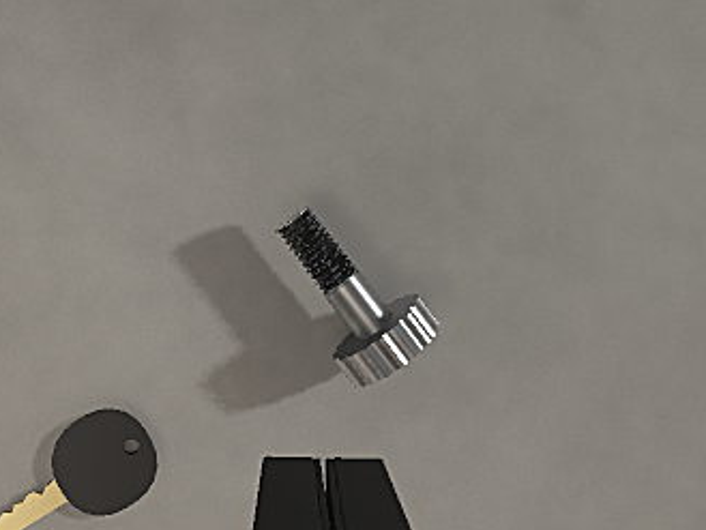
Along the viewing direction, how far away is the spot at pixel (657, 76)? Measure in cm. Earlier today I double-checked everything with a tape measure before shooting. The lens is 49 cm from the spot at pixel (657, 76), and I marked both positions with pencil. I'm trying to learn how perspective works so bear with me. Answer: 49 cm
